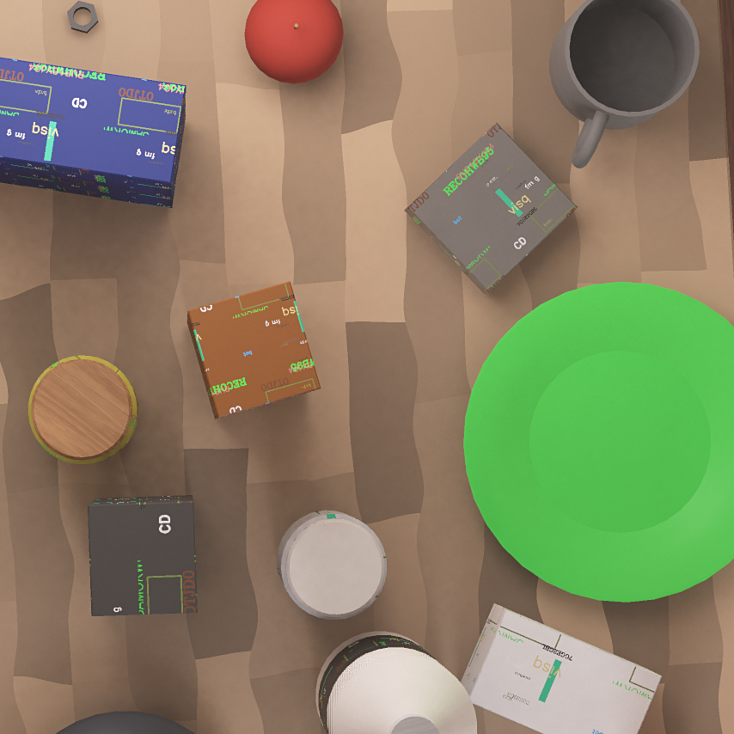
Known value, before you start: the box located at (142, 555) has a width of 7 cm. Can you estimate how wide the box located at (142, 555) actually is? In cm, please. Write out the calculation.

True size = 7.0 cm (as stated)
There's nothing to calculate: the width is 7.0 cm.
